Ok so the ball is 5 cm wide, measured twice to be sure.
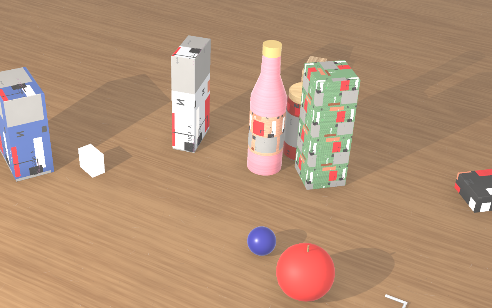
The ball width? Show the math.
Actual span ≈ 5.0 cm (your figure)
There's nothing to calculate: the width is 5.0 cm.
